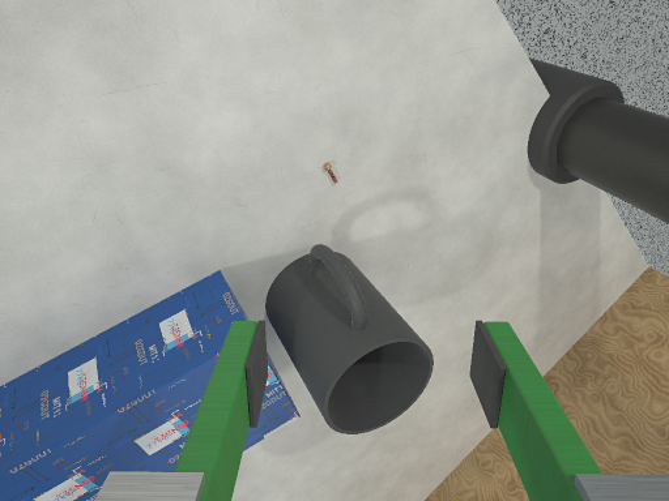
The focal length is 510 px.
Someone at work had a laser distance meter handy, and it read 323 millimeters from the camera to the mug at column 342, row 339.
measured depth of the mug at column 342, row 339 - 323 millimeters.
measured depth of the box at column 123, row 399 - 299 millimeters.
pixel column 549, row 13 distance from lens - 1198 millimeters.
